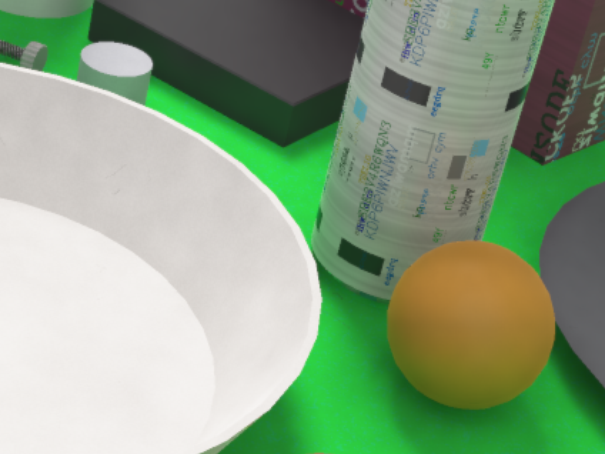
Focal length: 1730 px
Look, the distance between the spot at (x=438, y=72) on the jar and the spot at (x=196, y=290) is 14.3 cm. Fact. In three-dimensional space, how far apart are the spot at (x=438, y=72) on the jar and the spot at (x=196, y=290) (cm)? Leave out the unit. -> 14.3
